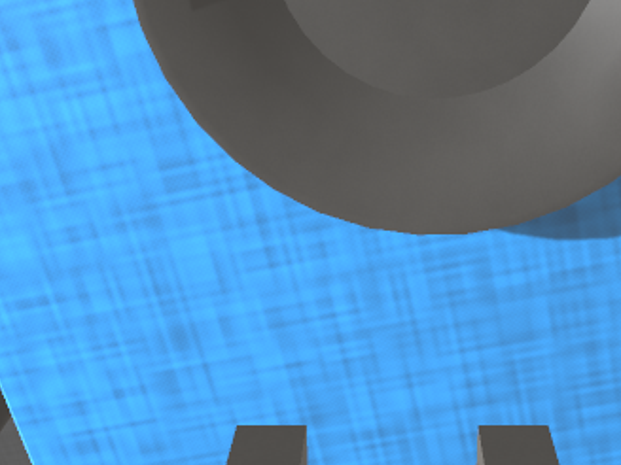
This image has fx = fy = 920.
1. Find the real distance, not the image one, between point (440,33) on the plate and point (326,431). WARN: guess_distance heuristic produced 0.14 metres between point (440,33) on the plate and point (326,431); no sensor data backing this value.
0.141 metres
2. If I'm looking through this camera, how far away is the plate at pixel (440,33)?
0.259 metres
